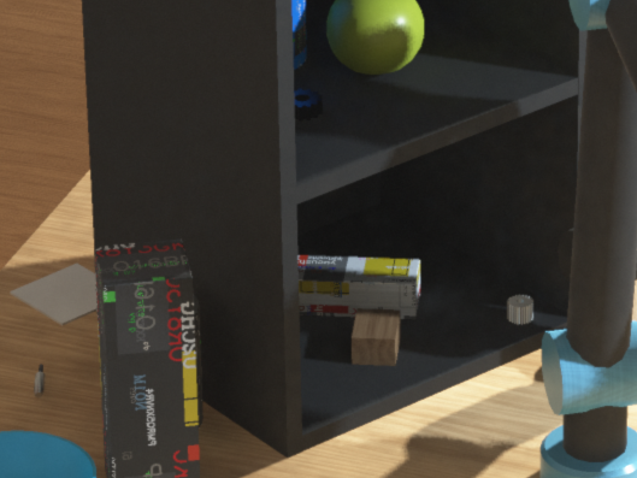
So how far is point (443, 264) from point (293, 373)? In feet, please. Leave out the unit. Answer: 1.1
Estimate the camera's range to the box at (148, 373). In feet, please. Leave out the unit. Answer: 11.4
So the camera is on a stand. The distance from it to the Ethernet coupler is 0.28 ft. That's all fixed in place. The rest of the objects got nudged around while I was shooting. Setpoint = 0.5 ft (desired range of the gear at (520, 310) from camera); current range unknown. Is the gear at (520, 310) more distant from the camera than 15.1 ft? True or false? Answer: False.
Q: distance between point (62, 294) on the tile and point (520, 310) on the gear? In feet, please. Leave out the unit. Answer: 1.4
